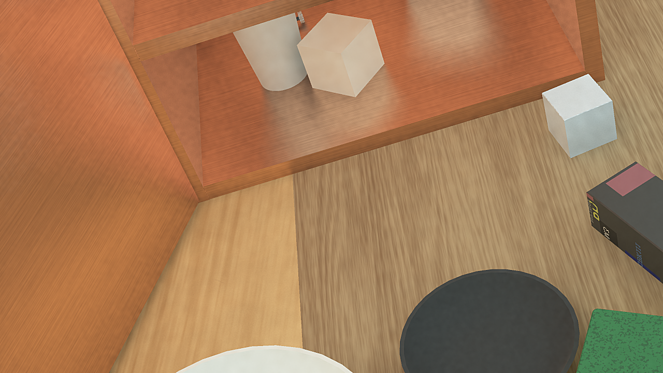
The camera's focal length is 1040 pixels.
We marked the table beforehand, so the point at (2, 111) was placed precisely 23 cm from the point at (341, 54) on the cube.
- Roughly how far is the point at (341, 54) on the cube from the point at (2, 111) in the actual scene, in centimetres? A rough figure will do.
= 23
